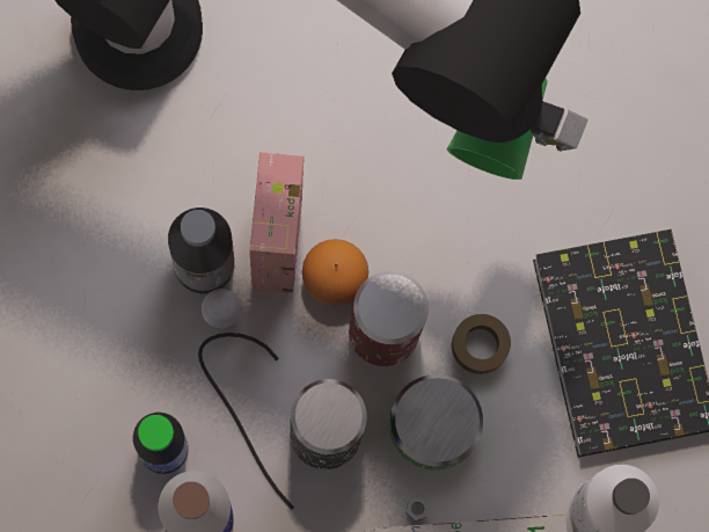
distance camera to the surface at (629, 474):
1.6 metres
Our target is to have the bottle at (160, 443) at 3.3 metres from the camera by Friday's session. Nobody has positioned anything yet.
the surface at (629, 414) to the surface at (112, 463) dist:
0.5 metres
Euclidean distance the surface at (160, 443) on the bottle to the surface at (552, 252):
0.4 metres
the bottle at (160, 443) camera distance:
1.6 metres
